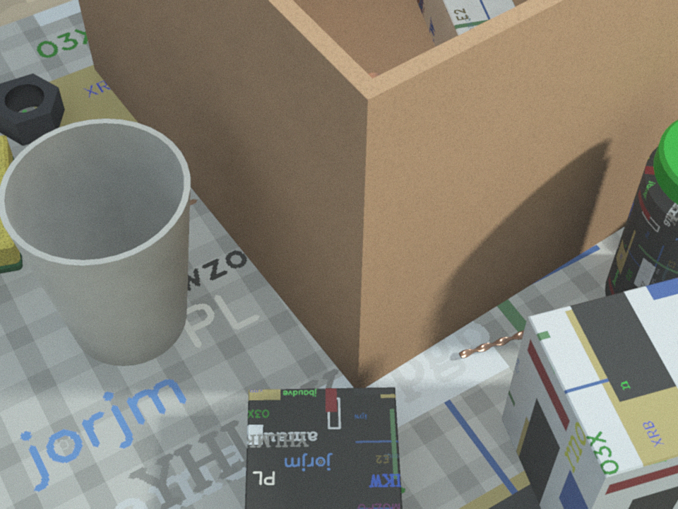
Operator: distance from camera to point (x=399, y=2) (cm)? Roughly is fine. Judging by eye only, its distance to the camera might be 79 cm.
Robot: 77 cm
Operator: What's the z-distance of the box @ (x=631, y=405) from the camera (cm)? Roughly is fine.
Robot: 47 cm
